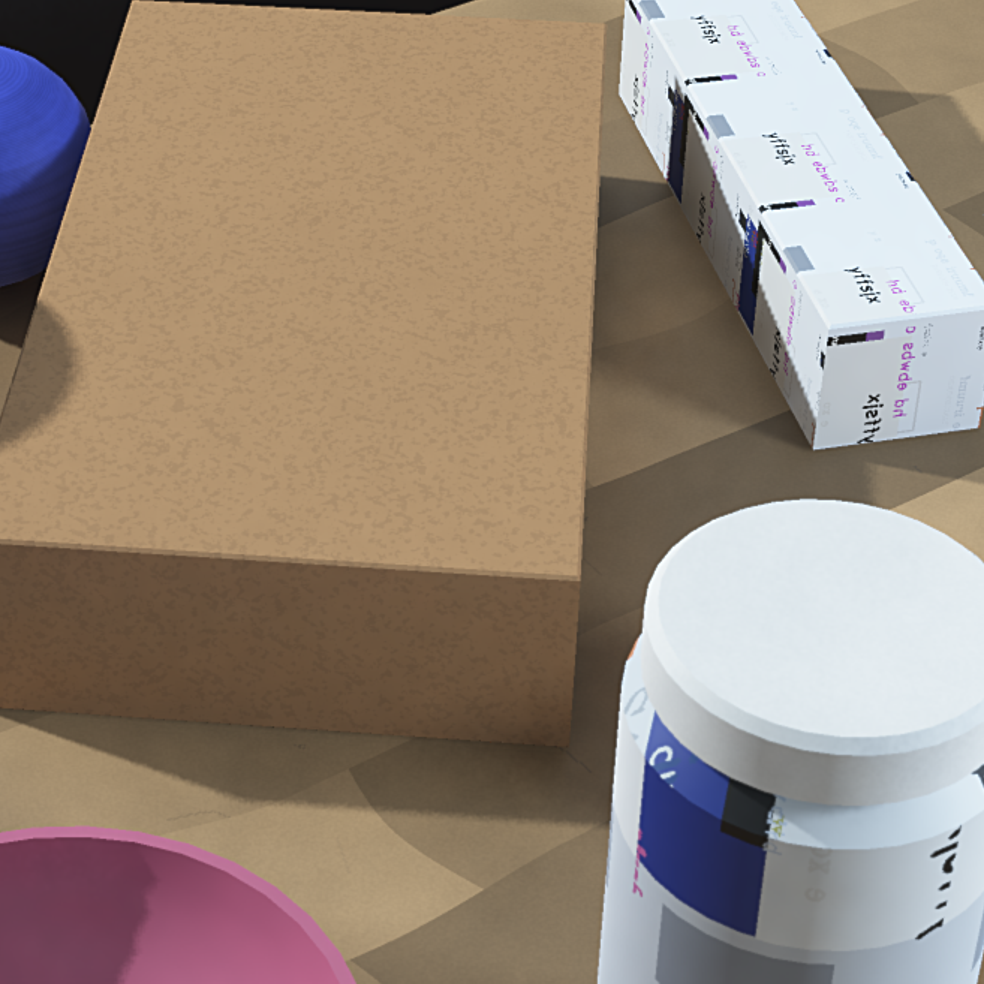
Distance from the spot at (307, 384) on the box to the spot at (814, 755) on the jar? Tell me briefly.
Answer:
Around 0.246 m, point to point.
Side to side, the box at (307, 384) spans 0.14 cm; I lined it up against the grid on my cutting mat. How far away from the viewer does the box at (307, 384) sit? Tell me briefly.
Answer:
Depth: 0.661 m.
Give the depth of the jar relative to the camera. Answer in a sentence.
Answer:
I'd say 0.437 m.
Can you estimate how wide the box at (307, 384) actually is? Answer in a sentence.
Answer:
Roughly 0.135 m. The 0.14 cm figure must have the wrong number or unit.
